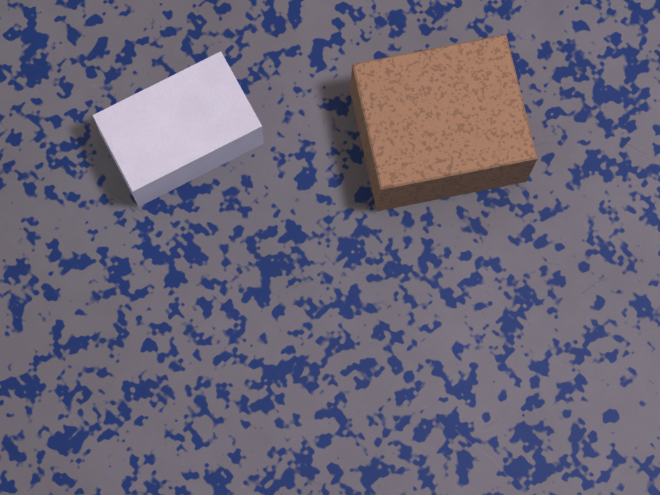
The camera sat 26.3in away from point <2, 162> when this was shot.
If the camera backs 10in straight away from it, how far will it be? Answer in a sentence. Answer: Going by the figure you gave, it's 36.3in.
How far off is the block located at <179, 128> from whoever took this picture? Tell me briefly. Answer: Depth: 25.5in.
